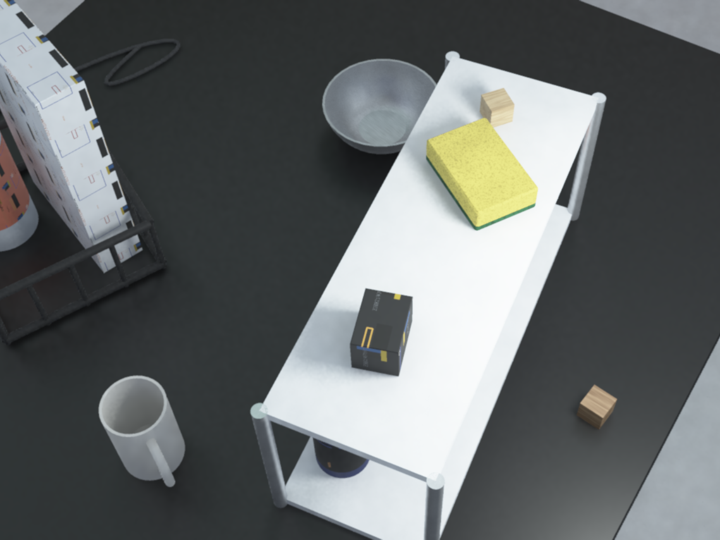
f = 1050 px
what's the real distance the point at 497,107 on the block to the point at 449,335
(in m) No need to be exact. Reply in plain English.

0.27 m

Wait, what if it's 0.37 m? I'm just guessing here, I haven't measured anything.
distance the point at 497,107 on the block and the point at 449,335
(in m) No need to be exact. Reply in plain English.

Roughly 0.27 m.

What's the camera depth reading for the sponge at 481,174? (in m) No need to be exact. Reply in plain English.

That's 1.07 m.

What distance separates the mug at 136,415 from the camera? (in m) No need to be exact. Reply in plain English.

About 1.16 m from the camera.

